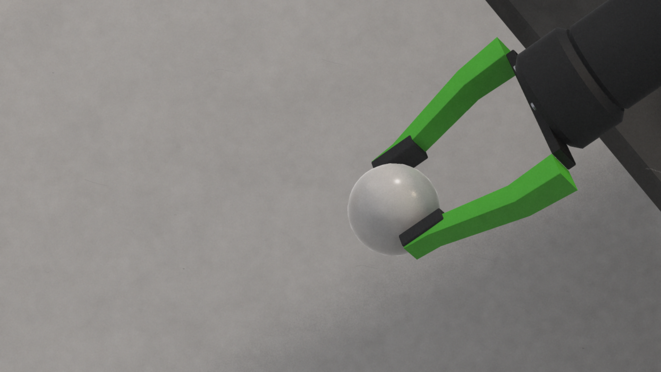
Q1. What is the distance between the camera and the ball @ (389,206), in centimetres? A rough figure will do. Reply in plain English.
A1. The depth is 123 centimeters.

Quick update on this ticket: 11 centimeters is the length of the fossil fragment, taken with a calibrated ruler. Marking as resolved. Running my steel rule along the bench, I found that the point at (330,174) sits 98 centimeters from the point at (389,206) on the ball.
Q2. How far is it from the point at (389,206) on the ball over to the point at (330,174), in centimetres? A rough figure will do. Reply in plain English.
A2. 98 centimeters

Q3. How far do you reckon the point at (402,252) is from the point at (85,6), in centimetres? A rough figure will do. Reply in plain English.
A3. 116 centimeters

